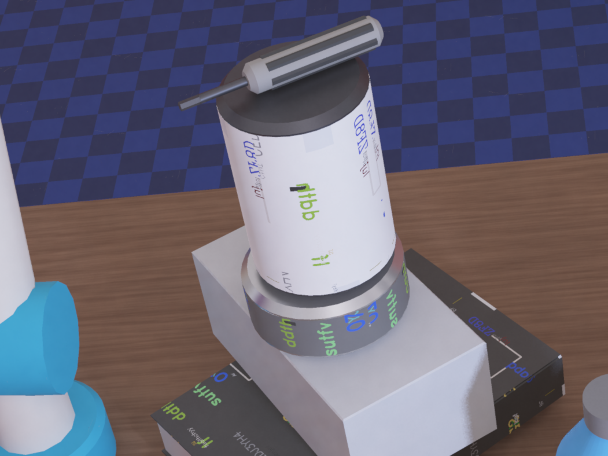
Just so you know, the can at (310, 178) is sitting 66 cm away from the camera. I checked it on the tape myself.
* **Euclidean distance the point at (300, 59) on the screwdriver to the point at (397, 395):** 14 cm
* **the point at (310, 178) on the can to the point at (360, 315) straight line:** 7 cm
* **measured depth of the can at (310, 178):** 66 cm
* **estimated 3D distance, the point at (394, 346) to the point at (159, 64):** 142 cm
